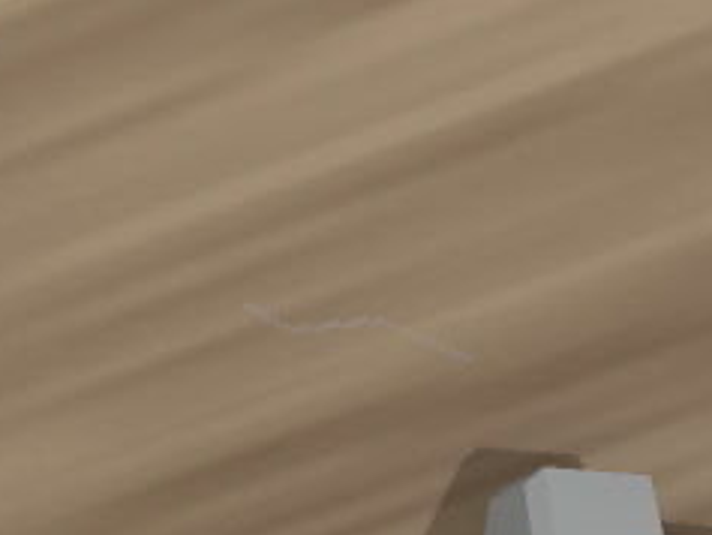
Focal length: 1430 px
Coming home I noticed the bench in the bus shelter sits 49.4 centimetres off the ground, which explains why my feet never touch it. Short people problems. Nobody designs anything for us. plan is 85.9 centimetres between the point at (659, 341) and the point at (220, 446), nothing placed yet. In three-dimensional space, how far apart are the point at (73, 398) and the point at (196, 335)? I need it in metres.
roughly 0.014 m

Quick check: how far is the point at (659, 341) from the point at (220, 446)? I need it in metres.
roughly 0.045 m

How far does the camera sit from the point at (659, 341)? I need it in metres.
roughly 0.143 m

